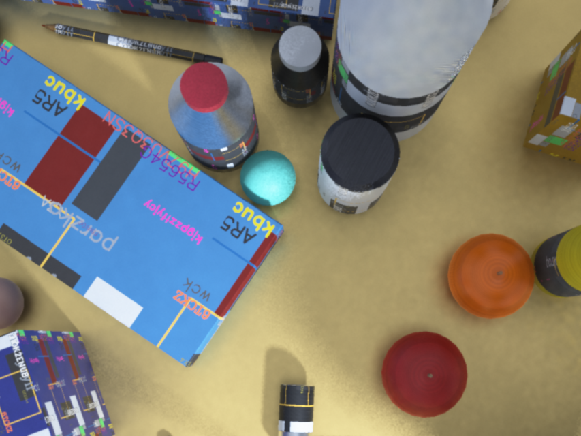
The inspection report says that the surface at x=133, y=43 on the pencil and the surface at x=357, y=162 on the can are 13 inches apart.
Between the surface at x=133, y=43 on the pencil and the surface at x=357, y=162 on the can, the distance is 13 inches.
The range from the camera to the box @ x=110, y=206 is 42.1 inches.
